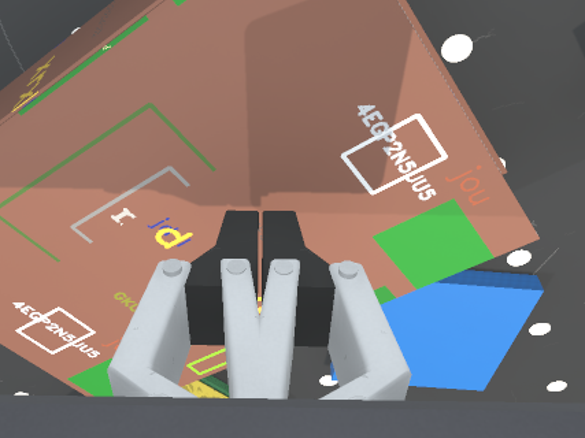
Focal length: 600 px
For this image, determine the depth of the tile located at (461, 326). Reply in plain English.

It's roughly 27.2 centimetres from the lens.

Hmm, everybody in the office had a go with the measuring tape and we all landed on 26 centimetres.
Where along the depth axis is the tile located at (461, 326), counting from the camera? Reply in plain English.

According to the information above, 26 centimetres.

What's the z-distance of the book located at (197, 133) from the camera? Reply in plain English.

Depth: 15.8 centimetres.

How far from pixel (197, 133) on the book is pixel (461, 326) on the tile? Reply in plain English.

Straight line: 15.6 centimetres.

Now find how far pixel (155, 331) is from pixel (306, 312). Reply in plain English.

I get 3.6 centimetres.

